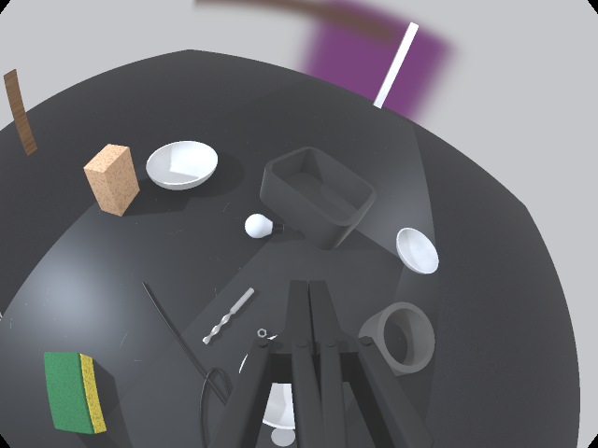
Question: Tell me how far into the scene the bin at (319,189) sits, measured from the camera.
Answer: 433 mm

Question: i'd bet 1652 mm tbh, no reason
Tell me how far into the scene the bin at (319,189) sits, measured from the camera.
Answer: 433 mm

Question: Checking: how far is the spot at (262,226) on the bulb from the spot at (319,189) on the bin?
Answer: 171 mm

